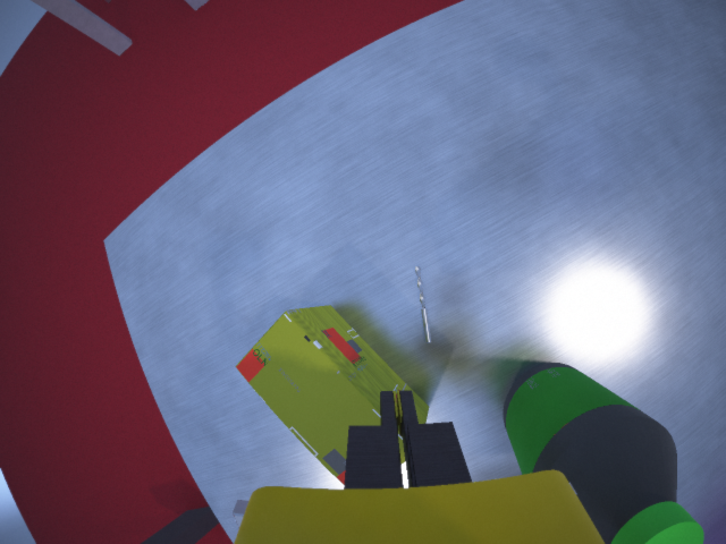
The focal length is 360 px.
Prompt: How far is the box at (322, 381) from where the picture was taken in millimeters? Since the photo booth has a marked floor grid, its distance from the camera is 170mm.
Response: 170mm

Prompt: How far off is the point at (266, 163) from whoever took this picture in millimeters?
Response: About 262mm

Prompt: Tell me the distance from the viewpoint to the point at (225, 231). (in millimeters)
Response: About 268mm

